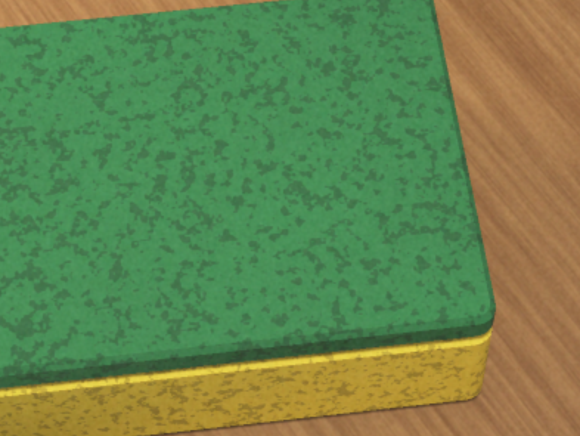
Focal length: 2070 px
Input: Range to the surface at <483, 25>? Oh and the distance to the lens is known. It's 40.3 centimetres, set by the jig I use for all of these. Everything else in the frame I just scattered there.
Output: 40.3 centimetres.
